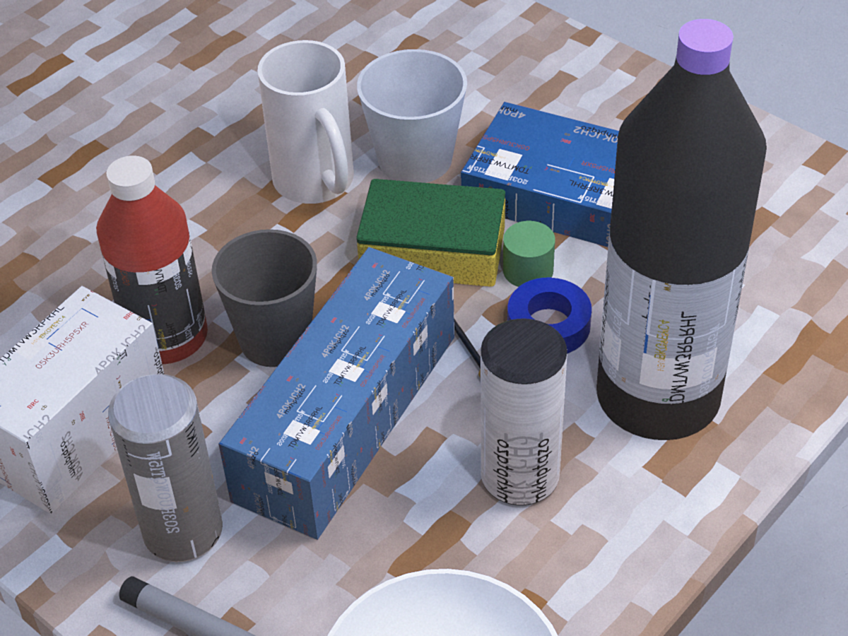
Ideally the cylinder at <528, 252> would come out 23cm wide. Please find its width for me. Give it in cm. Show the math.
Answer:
Distance: about 114.4 cm
Endpoints: (503, 254), (554, 254)
Apparent span = 554 - 503 = 51 px
Focal length: about 1540 px
True span = distance * apparent span / focal length = 114.4 * 51 / 1540 = 3.8 cm
